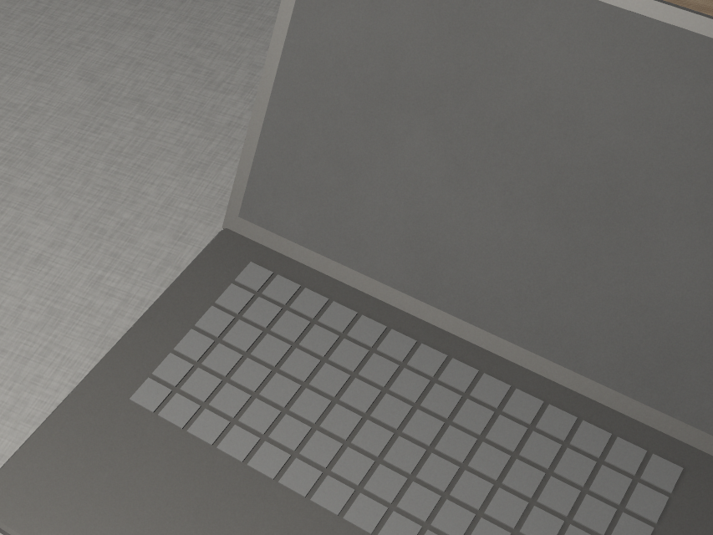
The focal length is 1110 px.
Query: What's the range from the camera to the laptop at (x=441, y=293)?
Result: 610 millimetres.
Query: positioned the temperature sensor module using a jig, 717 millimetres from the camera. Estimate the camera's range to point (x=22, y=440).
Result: 586 millimetres.
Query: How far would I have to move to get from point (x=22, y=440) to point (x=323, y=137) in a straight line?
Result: 231 millimetres.
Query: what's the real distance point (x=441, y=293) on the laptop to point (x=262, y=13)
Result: 312 millimetres.
